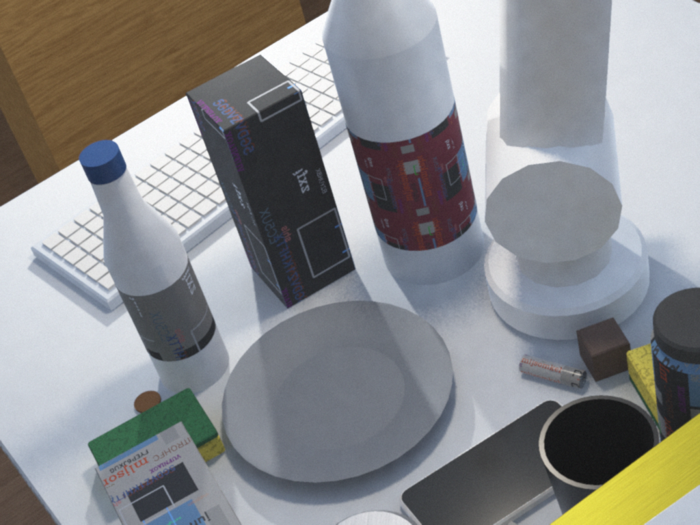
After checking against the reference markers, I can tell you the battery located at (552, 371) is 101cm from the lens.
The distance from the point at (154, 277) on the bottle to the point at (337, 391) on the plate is 17cm.
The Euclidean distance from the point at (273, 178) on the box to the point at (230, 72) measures 9cm.
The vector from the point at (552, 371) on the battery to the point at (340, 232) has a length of 23cm.
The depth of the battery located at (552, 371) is 101cm.
